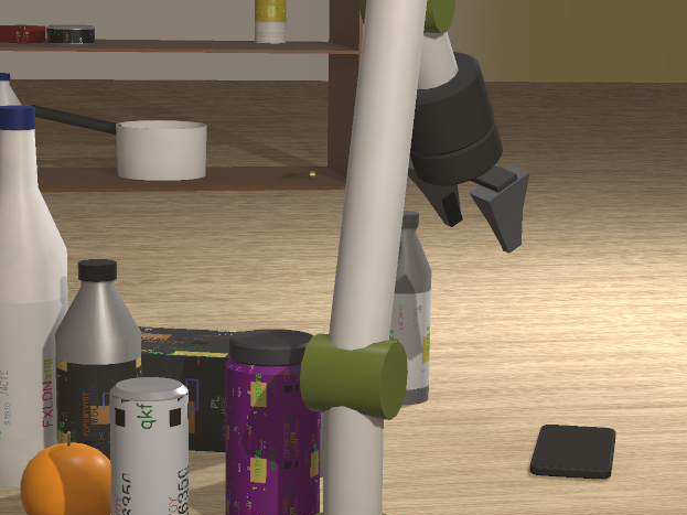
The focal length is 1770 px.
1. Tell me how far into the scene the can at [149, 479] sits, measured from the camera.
119.9 centimetres.
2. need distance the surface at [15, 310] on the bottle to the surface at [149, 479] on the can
26.6 centimetres.
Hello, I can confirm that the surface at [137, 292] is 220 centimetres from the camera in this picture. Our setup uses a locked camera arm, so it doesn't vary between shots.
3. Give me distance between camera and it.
220 centimetres.
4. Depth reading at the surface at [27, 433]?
139.4 centimetres.
